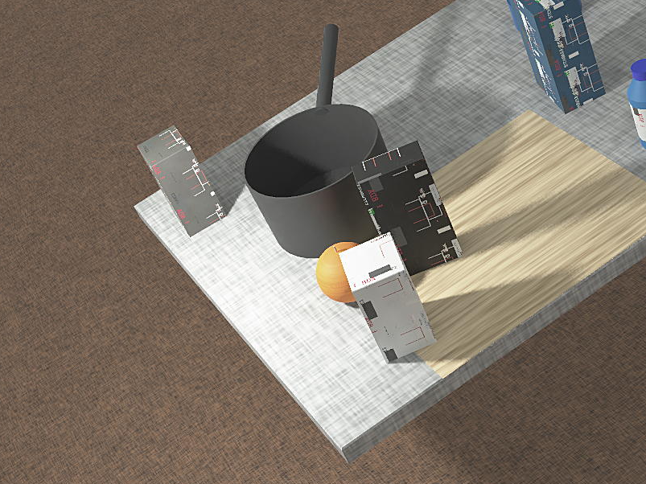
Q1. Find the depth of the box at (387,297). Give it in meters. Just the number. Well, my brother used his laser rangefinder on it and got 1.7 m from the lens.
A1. 1.7

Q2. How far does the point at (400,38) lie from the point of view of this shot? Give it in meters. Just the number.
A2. 2.29

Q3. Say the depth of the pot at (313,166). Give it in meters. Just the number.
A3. 2.08

